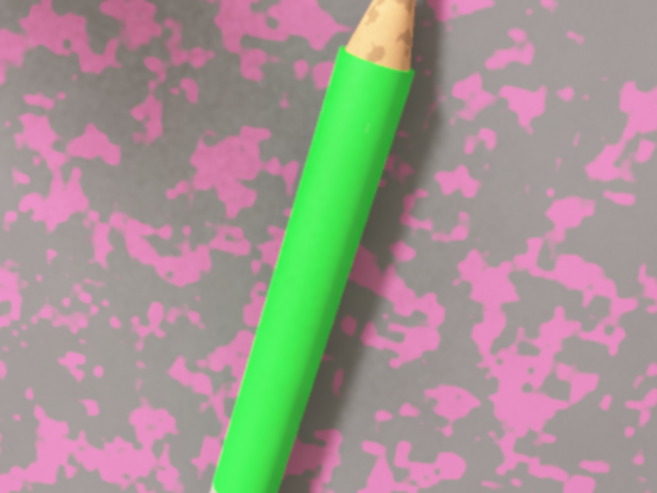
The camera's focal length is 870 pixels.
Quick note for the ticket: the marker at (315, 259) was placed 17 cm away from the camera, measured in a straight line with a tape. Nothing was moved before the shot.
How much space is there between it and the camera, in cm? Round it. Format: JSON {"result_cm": 17}
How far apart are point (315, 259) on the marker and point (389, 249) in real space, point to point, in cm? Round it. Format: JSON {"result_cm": 2}
